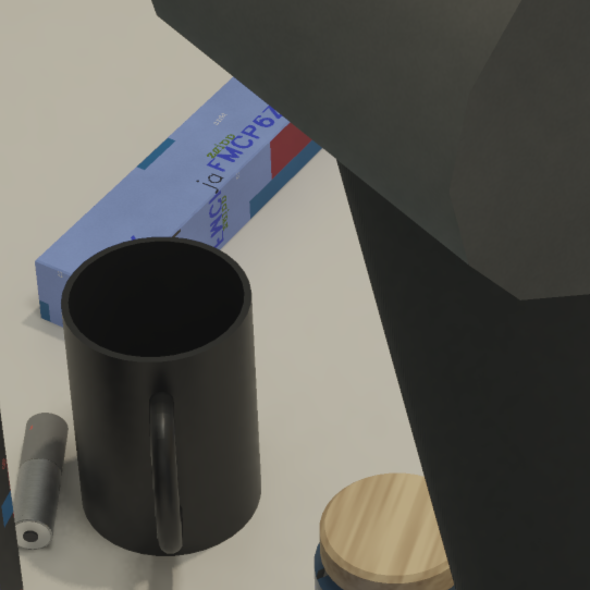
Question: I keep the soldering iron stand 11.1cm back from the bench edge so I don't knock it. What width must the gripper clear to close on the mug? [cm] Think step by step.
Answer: Distance ≈ 121.9 cm
Edge pixels: (72, 406), (256, 386)
Size in pixels = √((256 − 72)² + (406 − 386)²) = 185 px
Focal length ≈ 2980 px
Actual size = distance × size in pixels / focal length = 121.9 × 185 / 2980 = 7.6 cm
